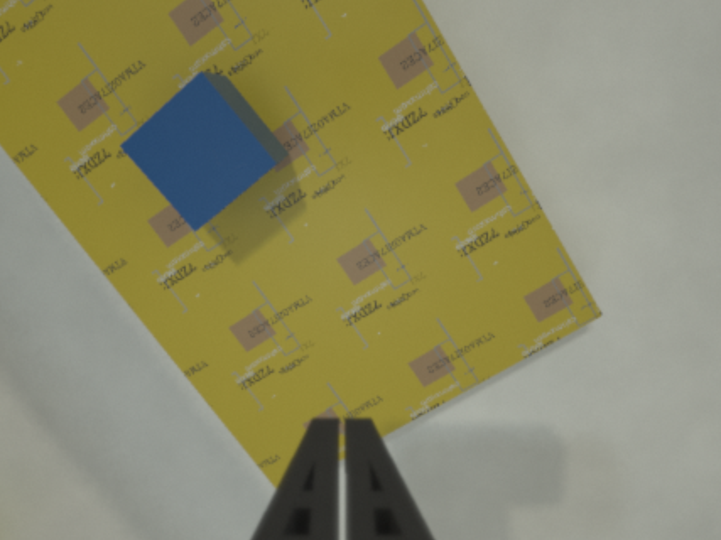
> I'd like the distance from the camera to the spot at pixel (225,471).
29 centimetres from the camera.
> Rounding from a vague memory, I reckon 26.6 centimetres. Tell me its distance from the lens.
I'd estimate 29 centimetres.
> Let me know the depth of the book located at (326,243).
22.9 centimetres.
